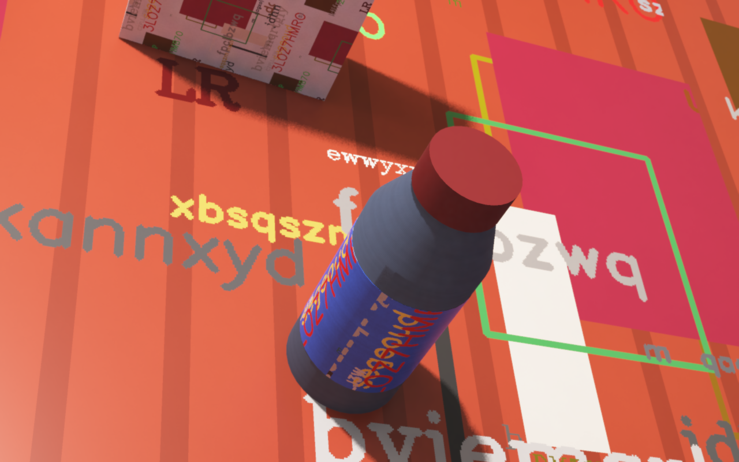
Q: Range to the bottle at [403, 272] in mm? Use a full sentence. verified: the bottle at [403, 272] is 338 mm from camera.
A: The depth of the bottle at [403, 272] is 338 mm.
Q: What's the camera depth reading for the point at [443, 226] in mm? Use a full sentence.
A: Relative to the camera, the point at [443, 226] sits at a depth of 331 mm.
